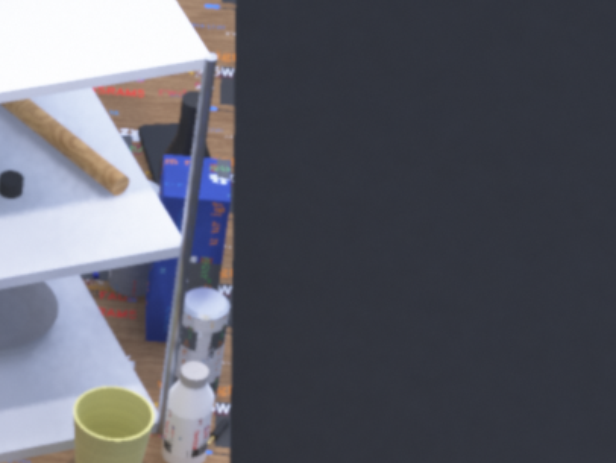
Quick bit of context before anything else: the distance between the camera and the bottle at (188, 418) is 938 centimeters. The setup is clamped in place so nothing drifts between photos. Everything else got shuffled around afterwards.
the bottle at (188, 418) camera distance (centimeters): 938
